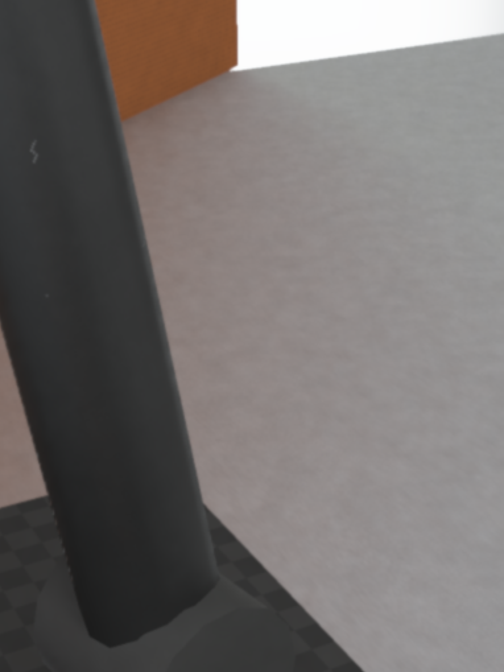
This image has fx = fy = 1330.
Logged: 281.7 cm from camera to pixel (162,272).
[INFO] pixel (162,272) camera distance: 281.7 cm
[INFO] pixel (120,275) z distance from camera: 31.6 cm
